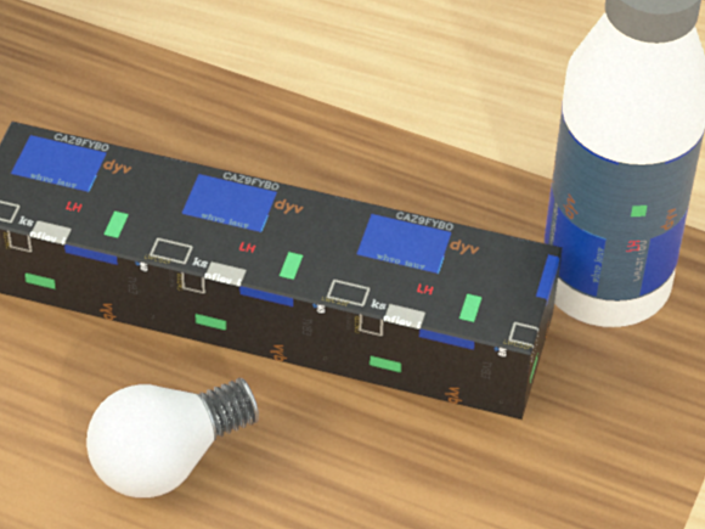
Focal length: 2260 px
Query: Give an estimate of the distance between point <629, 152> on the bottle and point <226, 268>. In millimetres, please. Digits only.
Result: 143
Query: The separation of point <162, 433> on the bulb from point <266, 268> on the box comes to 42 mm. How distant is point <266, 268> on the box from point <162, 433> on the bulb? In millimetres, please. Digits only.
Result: 42
